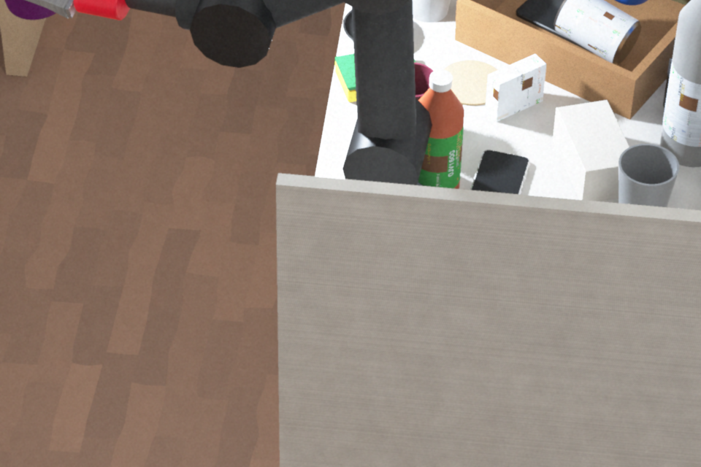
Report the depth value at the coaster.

The range from the camera to the coaster is 10.8 feet.

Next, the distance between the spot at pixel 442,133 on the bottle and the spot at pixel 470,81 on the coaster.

The straight-line distance between the spot at pixel 442,133 on the bottle and the spot at pixel 470,81 on the coaster is 0.9 feet.

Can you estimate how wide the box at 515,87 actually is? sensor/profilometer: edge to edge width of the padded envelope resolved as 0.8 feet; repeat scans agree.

The physical width of the box at 515,87 comes out to 0.3 feet.

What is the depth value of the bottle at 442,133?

The bottle at 442,133 is at a depth of 9.9 feet.

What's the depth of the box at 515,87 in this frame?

Seen from the camera, the box at 515,87 lies at a depth of 10.5 feet.

